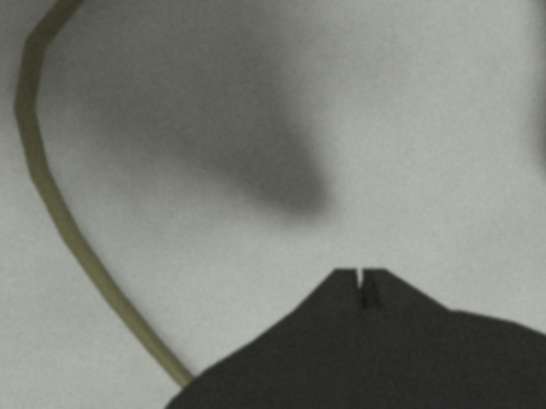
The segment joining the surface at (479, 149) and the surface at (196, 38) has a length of 3.2 inches.
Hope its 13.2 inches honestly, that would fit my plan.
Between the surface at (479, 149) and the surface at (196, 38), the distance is 3.2 inches.
